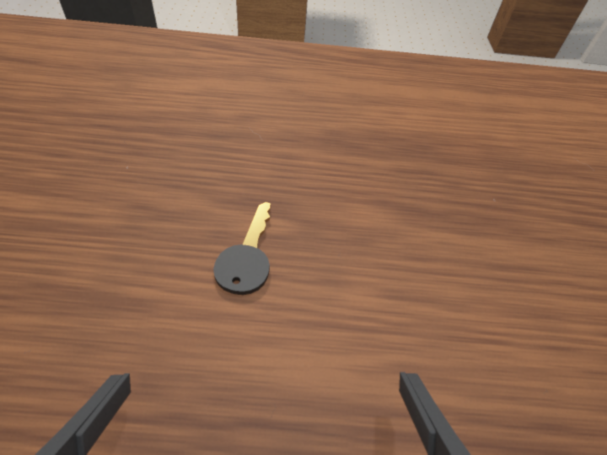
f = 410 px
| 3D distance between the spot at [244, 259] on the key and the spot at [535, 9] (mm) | 2276 |
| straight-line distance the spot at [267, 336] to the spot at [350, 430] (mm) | 49 |
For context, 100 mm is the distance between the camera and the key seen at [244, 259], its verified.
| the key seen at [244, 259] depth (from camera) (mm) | 100 |
